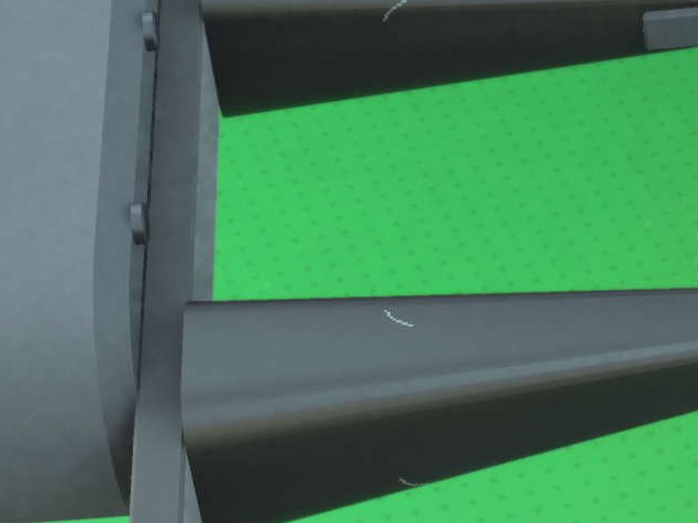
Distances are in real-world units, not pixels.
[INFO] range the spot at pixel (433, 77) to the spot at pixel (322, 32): 1.6 centimeters
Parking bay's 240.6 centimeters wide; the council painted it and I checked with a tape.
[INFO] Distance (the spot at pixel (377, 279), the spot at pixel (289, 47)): 175 centimeters
